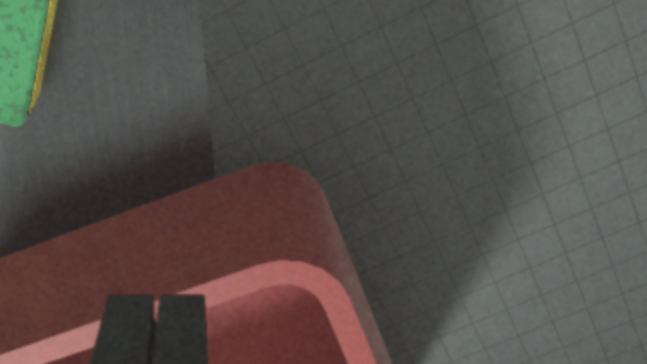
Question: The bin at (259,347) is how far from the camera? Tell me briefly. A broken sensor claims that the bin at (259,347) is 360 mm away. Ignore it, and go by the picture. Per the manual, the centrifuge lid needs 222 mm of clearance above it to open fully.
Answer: The depth of the bin at (259,347) is 313 mm.

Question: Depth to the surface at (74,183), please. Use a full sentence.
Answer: The surface at (74,183) has a depth from the camera of 280 mm.

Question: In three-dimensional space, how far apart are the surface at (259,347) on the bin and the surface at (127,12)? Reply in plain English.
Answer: Straight-line distance, the surface at (259,347) on the bin to the surface at (127,12): 128 mm.

